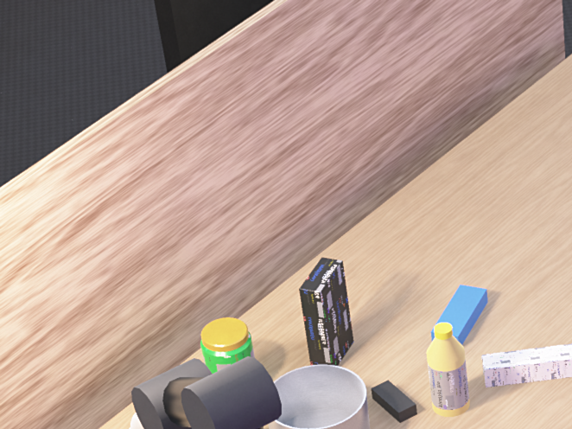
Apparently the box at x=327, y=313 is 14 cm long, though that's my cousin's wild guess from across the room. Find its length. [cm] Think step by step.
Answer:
Distance from the camera ≈ 401.3 cm
Edges: (319, 261), (333, 364)
Apparent size = √((333 − 319)² + (364 − 261)²) = 104 px
Focal length ≈ 2340 px
Real size = distance from the camera × apparent size / focal length = 401.3 × 104 / 2340 = 17.8 cm
